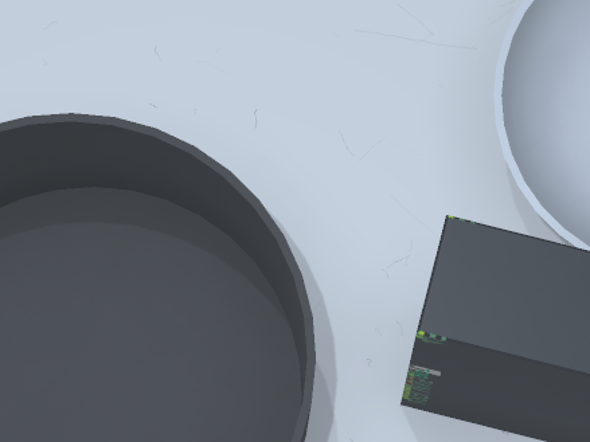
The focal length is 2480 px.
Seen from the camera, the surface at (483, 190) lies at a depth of 95.3 centimeters.
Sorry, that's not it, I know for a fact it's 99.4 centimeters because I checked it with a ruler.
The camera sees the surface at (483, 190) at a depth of 99.4 centimeters.
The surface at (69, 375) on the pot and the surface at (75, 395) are 0.8 centimeters apart.
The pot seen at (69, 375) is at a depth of 97.6 centimeters.
